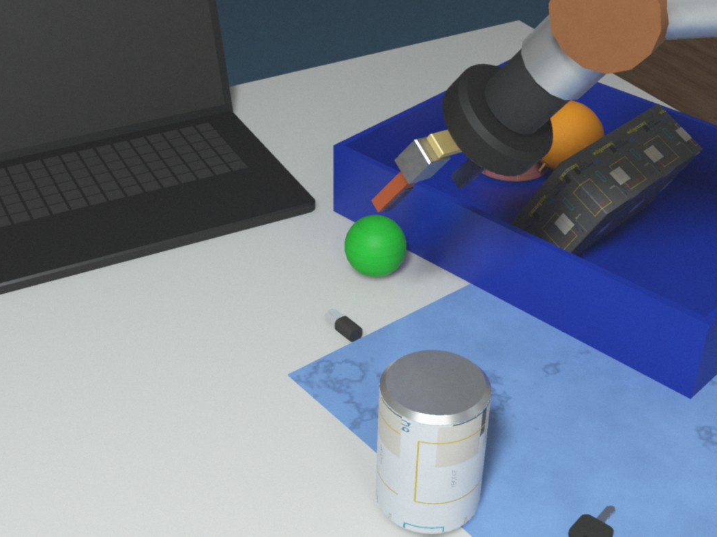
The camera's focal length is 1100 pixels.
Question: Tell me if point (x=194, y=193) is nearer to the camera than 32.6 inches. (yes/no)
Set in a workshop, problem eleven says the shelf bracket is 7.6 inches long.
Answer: no

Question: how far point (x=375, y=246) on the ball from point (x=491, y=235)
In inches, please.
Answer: around 4 inches

